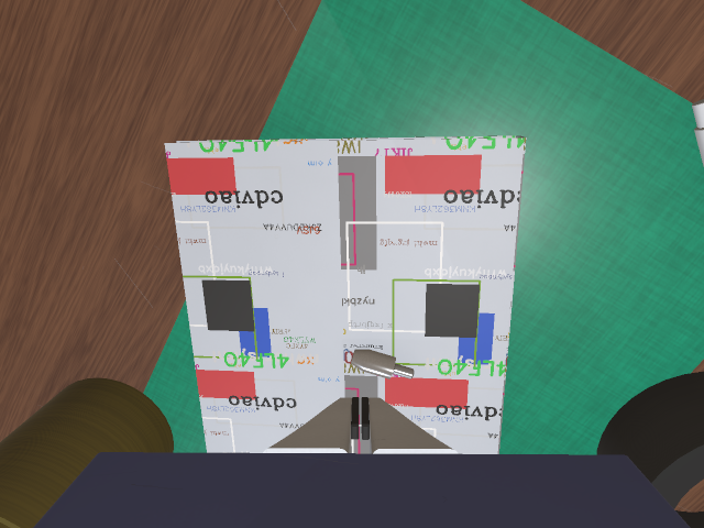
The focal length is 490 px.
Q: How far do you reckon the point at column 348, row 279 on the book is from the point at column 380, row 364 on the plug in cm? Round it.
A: 5 centimeters.
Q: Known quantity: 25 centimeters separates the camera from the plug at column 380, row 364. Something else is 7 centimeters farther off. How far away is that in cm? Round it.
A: 32 centimeters.
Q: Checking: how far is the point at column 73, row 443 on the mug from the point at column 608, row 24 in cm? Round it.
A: 32 centimeters.
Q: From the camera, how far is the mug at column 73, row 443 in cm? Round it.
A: 25 centimeters.
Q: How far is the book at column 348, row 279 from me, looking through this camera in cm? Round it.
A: 25 centimeters.
